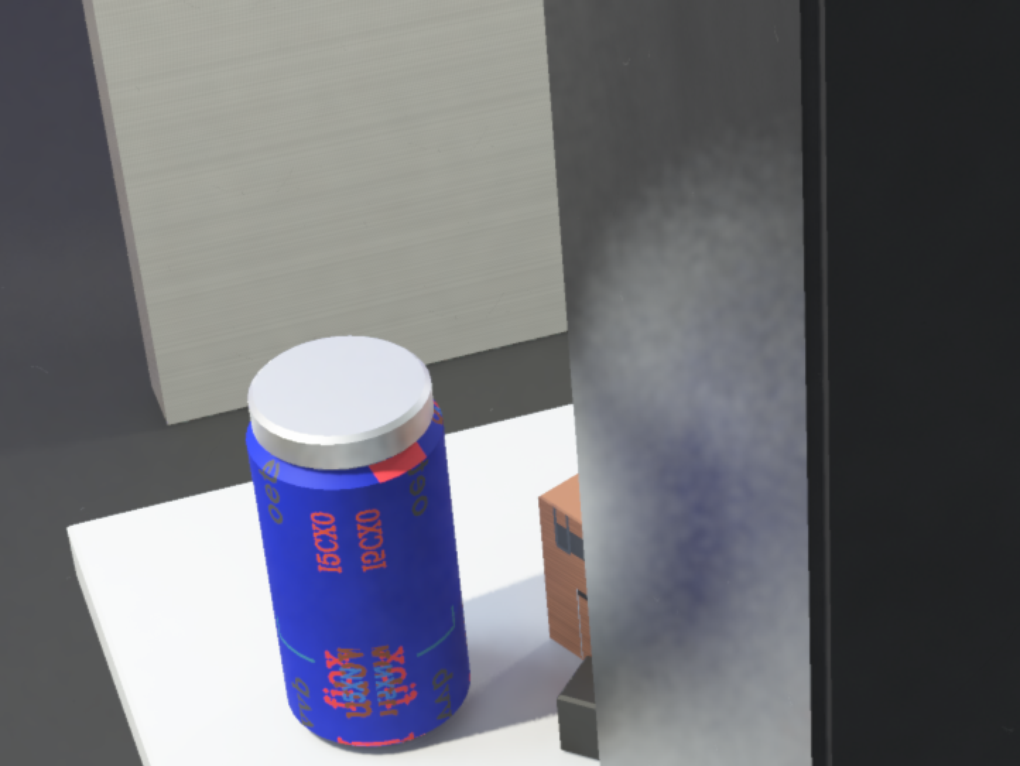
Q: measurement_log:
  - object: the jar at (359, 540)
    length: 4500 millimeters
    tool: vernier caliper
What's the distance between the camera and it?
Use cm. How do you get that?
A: 4500 millimeters can't be right, so I'll go by the picture.
True size: about 15.8 cm
Endpoints: (330, 338), (394, 743)
Size in the image = sqrt((394 - 330)^2 + (743 - 338)^2) = 410 px
Focal length: about 3110 px
Distance from the camera = focal length * true size / size in the image = 3110 * 15.8 / 410 = 119.8 cm
